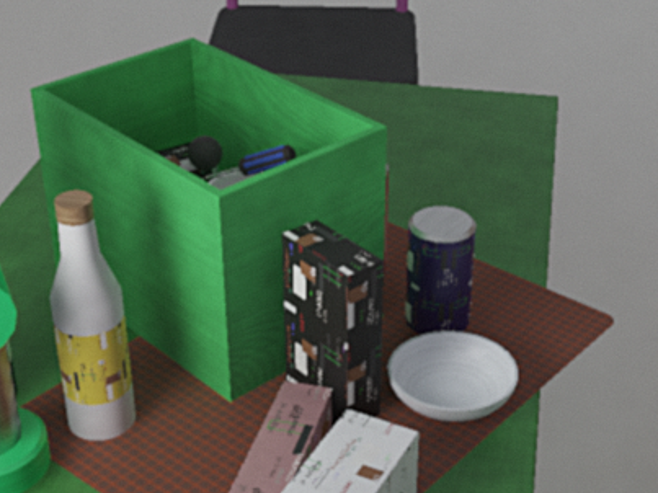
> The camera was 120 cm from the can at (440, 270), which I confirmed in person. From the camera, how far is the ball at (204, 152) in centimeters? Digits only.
126.1
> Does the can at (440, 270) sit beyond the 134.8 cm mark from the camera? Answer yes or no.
no
